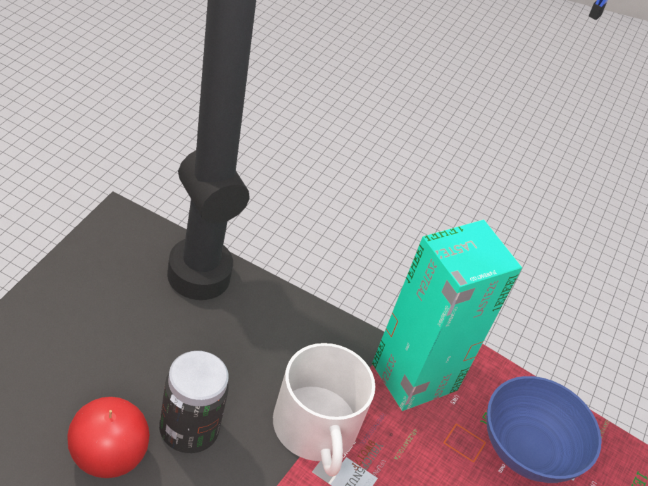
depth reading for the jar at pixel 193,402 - 89.9 cm
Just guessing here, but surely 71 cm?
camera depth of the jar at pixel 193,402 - 89.9 cm
